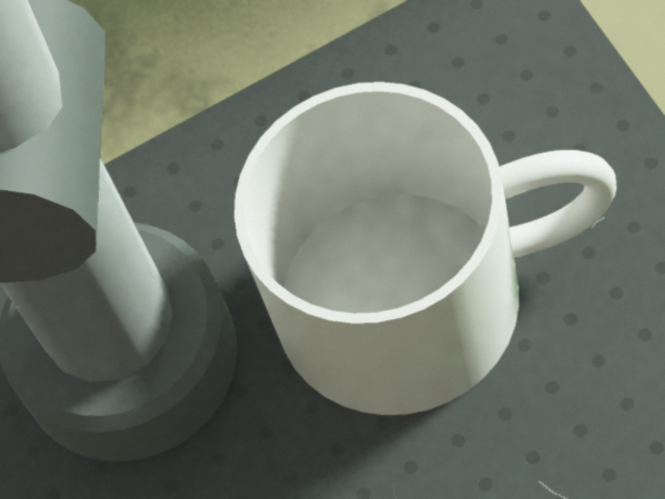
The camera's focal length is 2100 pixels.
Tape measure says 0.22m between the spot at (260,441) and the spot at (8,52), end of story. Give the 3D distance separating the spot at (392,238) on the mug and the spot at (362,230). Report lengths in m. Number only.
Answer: 0.01
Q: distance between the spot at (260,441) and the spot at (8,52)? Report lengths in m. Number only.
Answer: 0.22
